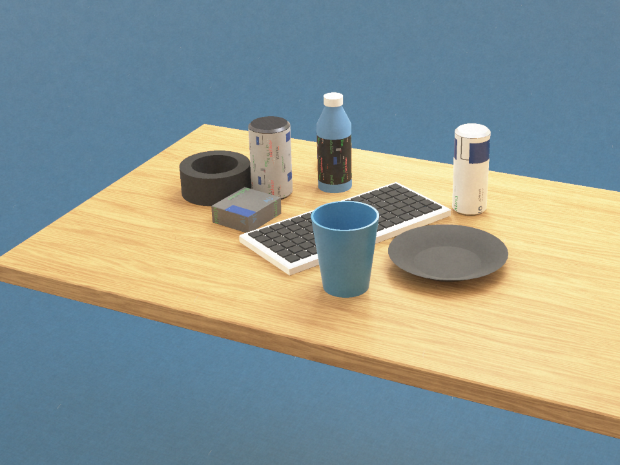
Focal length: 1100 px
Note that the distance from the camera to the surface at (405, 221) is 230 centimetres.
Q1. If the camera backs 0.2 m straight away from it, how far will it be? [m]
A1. 2.5 m.

